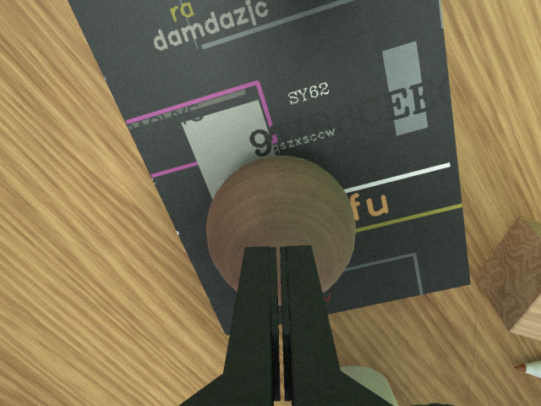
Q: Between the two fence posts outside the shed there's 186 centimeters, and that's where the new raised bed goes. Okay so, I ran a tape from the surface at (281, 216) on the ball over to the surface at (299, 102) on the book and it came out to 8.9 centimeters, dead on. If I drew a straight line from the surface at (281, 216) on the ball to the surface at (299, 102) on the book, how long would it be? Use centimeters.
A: 8.9 cm.
